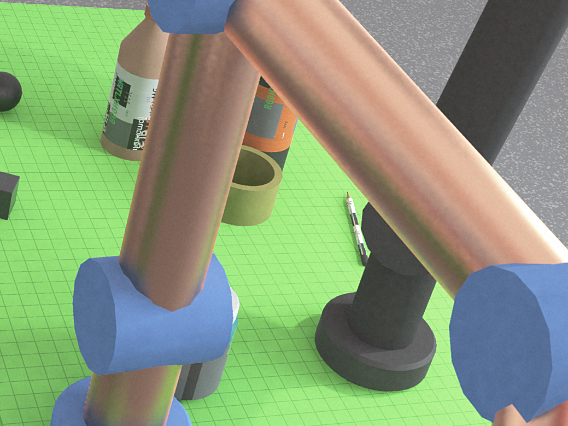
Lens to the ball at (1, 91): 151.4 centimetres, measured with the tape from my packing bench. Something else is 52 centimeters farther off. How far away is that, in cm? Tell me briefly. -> It works out to 203.4 centimeters.
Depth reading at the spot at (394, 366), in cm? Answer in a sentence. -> The camera sees the spot at (394, 366) at a depth of 128.4 centimeters.
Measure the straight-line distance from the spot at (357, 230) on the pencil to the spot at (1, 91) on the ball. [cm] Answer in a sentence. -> A straight line from the spot at (357, 230) on the pencil to the spot at (1, 91) on the ball would be 43.4 centimeters long.
